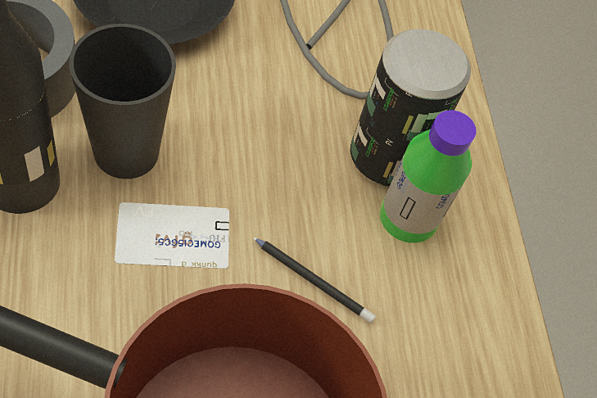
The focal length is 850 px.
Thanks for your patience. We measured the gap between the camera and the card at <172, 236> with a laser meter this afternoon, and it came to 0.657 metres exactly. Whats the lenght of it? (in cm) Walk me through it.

Distance from the camera ~ 65.7 cm (given)
Edge pixels: (117, 232), (228, 238)
Size in pixels = sqrt((228 - 117)**2 + (238 - 232)**2) = 111 px
Actual size = distance from the camera * size in pixels / focal length = 65.7 * 111 / 850 = 8.6 cm
